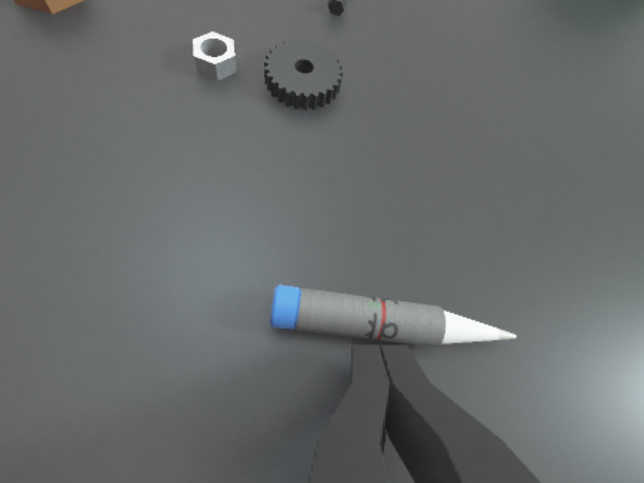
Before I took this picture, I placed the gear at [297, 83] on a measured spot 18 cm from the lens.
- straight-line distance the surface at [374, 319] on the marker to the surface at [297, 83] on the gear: 12 cm
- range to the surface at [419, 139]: 19 cm
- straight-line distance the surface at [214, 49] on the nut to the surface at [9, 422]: 18 cm
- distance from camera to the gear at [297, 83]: 18 cm
